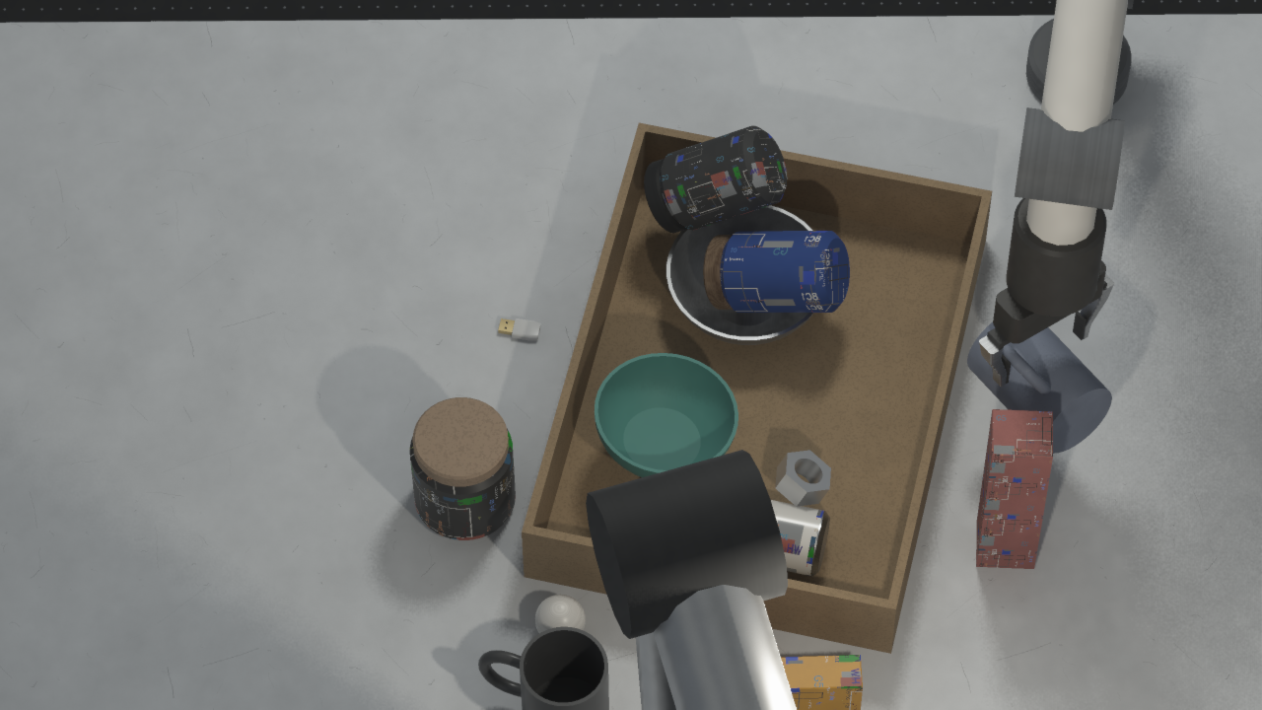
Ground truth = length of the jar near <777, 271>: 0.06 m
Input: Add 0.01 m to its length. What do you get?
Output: 0.07 m.
